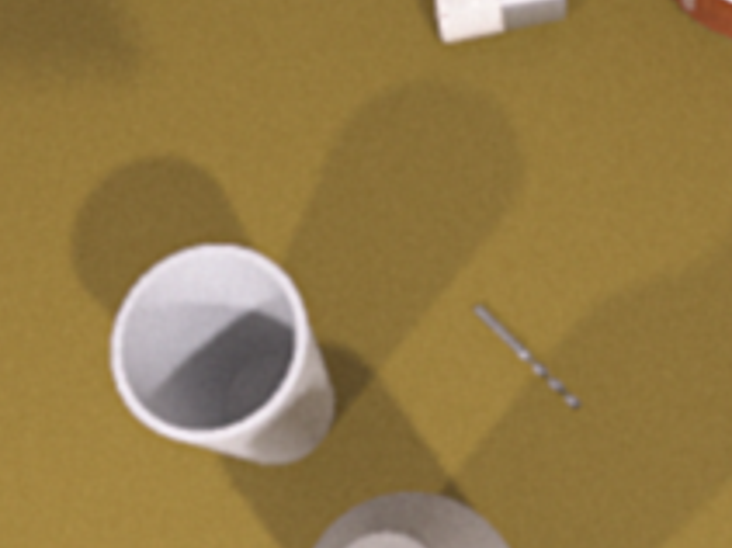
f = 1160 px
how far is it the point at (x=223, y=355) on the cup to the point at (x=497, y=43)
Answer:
17.6 centimetres.
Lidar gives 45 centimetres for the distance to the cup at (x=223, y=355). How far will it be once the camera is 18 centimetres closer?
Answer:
27 centimetres.
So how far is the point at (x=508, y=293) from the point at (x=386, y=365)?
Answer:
5.5 centimetres.
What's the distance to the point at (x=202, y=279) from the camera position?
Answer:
40.2 centimetres.
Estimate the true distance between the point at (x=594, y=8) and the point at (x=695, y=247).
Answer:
11.2 centimetres.
